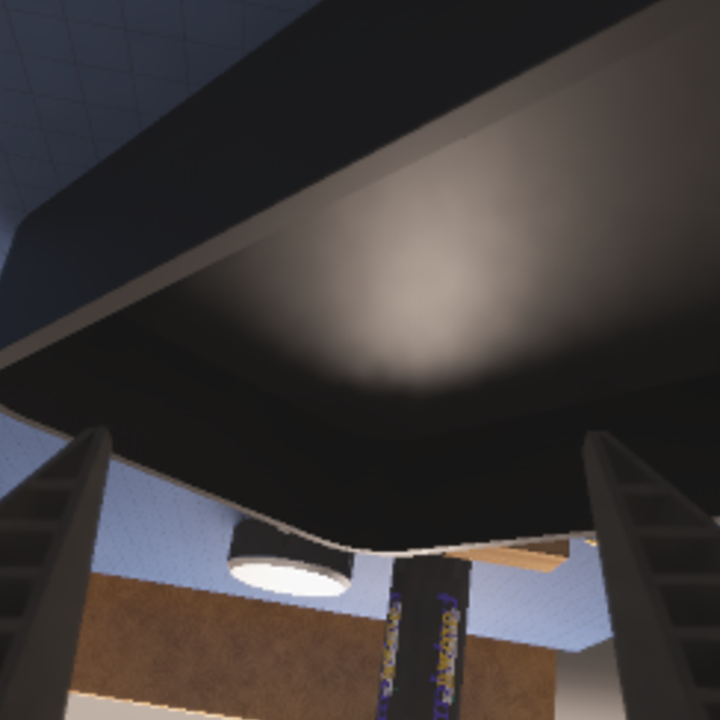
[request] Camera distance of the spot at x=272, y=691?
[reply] About 901 millimeters from the camera.
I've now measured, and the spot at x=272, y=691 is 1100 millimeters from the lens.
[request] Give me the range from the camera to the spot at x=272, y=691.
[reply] That's given as 1100 millimeters.
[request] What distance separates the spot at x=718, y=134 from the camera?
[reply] The camera is 277 millimeters from the spot at x=718, y=134.
